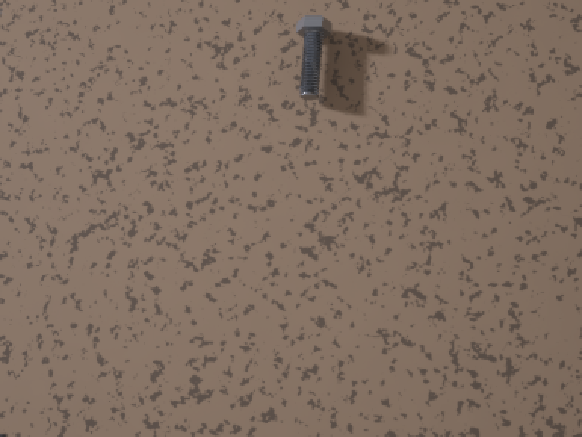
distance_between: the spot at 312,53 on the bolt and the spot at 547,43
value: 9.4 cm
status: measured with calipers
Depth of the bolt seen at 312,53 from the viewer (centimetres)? around 25 cm
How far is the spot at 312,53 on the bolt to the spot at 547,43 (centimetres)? 9.4 cm
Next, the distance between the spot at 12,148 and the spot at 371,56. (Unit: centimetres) around 15.5 cm
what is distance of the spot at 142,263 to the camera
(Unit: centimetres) around 25.4 cm
